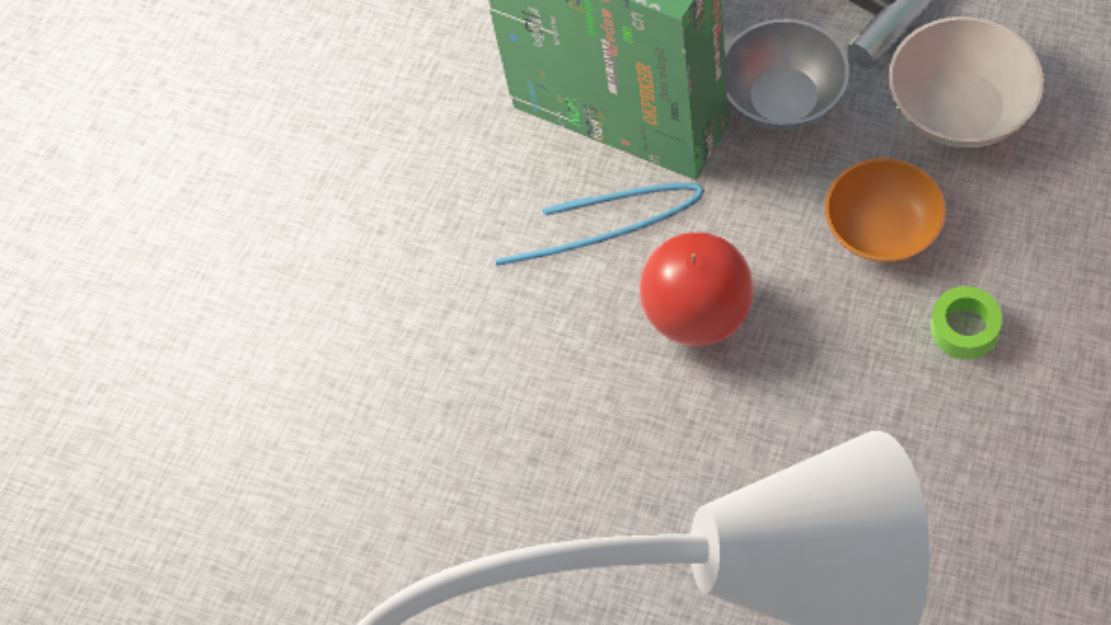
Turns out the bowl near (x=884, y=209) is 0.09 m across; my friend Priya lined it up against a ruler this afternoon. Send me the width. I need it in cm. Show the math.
Real span ≈ 9.0 cm (as stated)
So the width is 9.0 cm.
